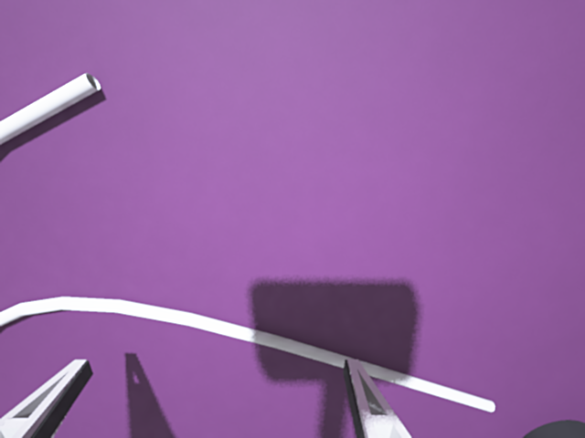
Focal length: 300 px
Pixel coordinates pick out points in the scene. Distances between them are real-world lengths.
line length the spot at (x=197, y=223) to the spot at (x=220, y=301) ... 0.04 metres
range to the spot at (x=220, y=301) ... 0.13 metres
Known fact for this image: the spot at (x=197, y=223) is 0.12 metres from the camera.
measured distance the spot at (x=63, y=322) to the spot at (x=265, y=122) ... 0.13 metres
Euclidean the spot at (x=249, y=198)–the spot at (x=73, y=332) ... 0.11 metres
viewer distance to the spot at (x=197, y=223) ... 0.12 metres
